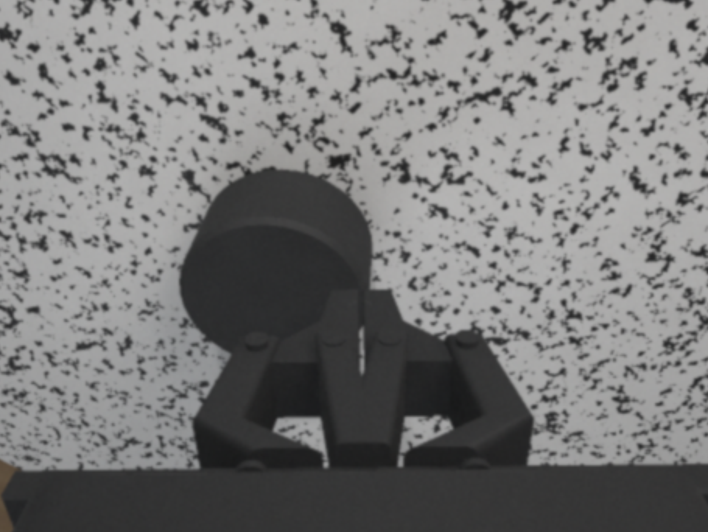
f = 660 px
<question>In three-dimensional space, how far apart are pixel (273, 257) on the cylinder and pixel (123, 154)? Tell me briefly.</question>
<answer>Straight line: 53 mm.</answer>
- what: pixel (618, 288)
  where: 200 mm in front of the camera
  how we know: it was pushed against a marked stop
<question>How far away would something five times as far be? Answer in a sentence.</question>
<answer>It works out to 1000 mm.</answer>
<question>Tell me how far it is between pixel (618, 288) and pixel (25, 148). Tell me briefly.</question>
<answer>176 mm</answer>
